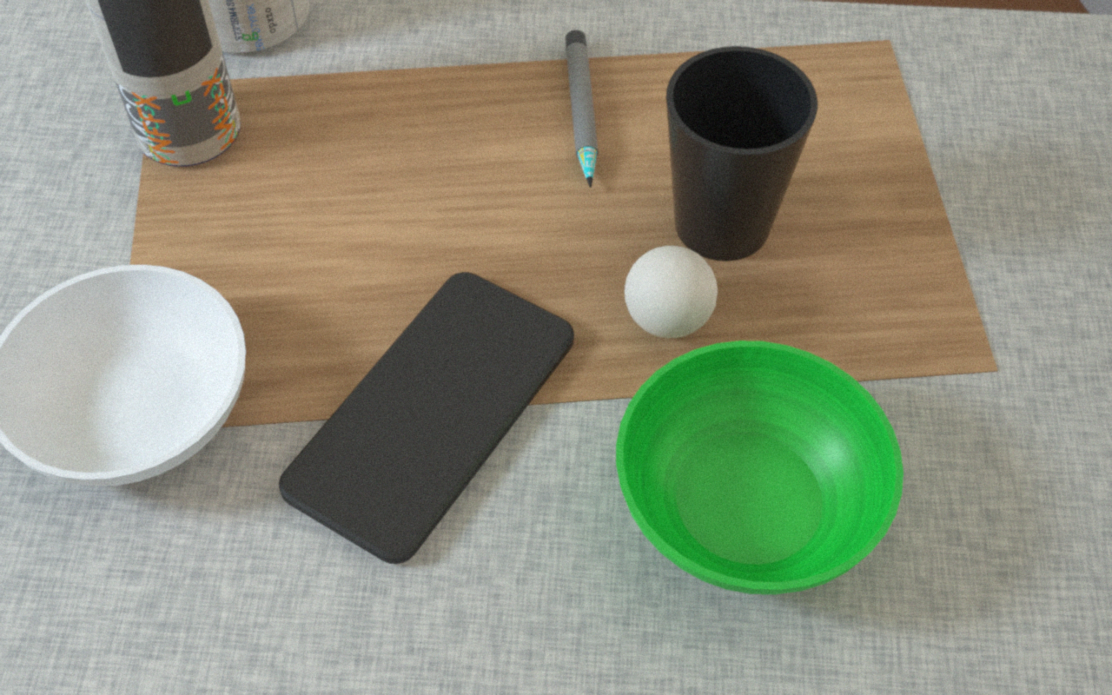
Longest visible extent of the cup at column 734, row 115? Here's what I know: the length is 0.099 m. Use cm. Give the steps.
Physical span ≈ 9.9 cm (your figure)
There's nothing to calculate: the length is 9.9 cm.
